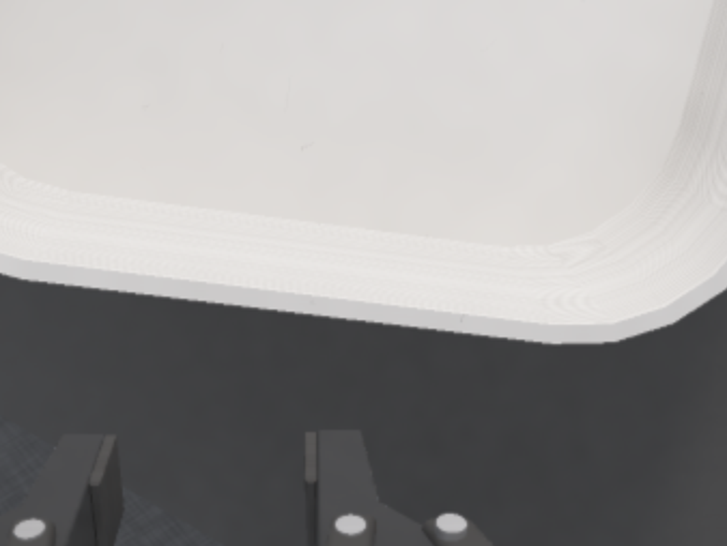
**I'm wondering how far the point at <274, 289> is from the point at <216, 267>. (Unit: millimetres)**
20 mm

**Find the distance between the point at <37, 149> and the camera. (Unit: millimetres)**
321 mm

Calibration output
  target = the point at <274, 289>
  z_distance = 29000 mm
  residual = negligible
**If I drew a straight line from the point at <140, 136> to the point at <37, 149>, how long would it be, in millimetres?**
34 mm

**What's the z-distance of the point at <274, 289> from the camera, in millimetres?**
Roughly 274 mm. The 29000 mm figure must have the wrong number or unit.

